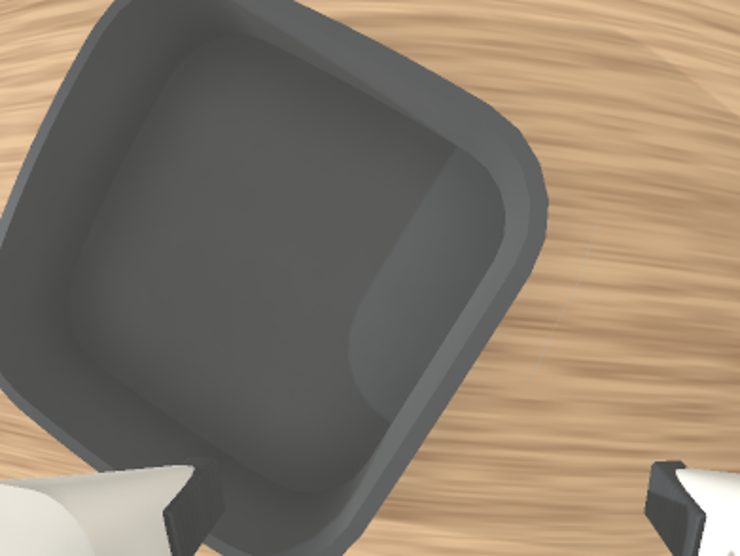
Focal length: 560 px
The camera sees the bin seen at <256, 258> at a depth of 26.9 cm.
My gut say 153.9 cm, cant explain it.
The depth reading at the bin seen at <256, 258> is 26.9 cm.
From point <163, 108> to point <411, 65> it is 14.7 cm.
